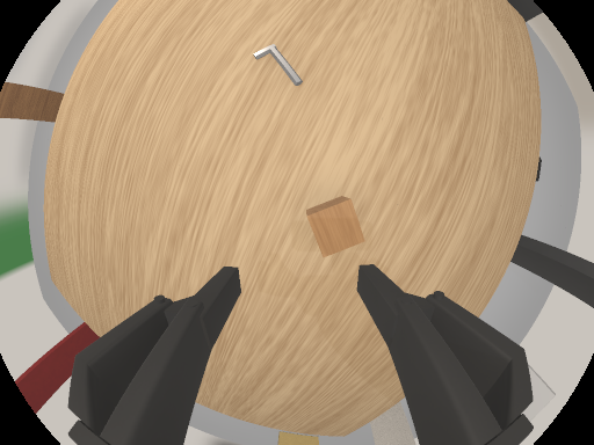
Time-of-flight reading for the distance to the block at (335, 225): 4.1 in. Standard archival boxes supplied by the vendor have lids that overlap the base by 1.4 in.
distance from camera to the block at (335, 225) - 4.1 in.
